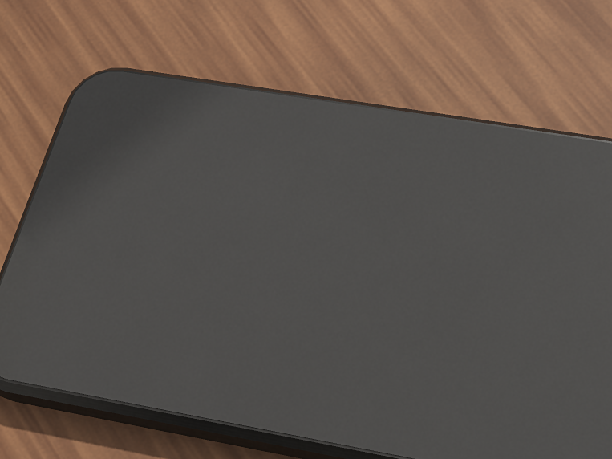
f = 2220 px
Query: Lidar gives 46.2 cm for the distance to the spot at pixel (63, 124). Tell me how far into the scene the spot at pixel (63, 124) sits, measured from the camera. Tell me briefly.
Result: From what you told me, 46.2 cm.
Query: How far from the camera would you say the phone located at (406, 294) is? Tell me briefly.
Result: That's 42.6 cm.
